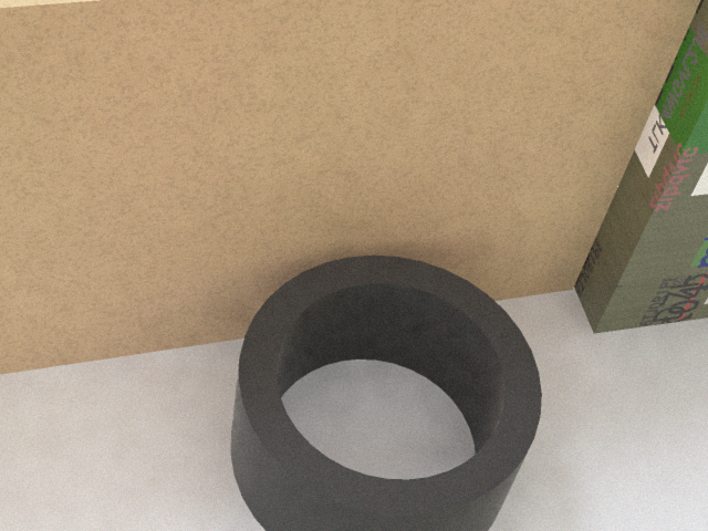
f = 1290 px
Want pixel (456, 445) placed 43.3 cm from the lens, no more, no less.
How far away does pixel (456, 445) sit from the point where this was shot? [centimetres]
around 46.7 cm
